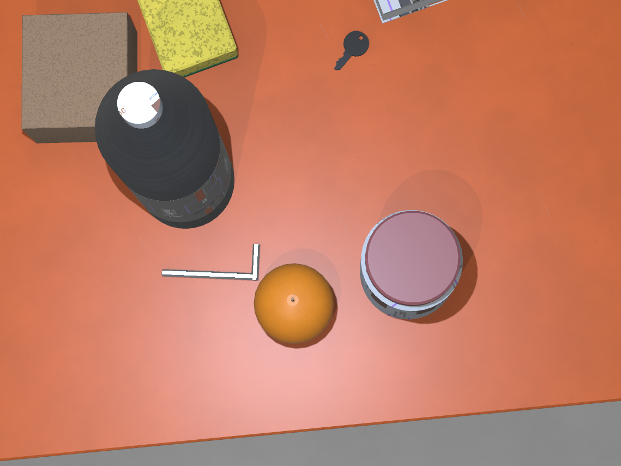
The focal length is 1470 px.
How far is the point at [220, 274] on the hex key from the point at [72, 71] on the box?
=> 22.1 centimetres.
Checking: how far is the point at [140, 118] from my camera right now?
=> 102.3 centimetres.
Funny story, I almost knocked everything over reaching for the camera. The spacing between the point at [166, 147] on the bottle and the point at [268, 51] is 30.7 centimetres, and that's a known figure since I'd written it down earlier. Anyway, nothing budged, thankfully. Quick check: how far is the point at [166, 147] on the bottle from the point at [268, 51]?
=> 30.7 centimetres.
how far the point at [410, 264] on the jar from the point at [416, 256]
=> 0.8 centimetres.
